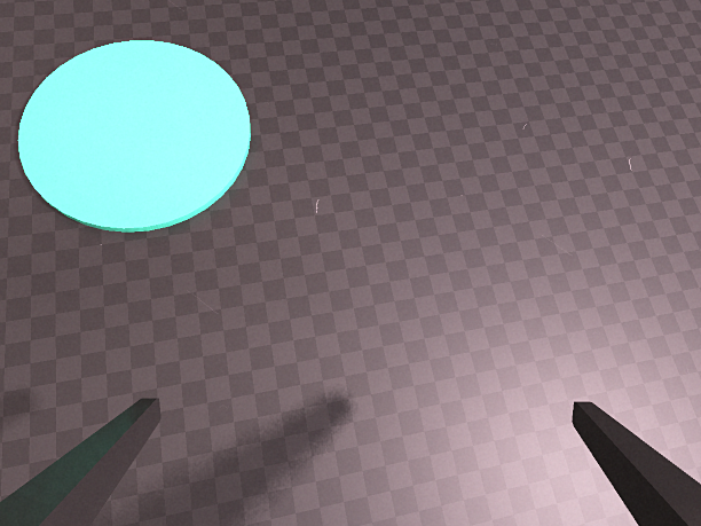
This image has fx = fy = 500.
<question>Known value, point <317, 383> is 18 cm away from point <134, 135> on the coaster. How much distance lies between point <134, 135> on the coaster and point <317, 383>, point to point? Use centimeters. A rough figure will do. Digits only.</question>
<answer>18</answer>
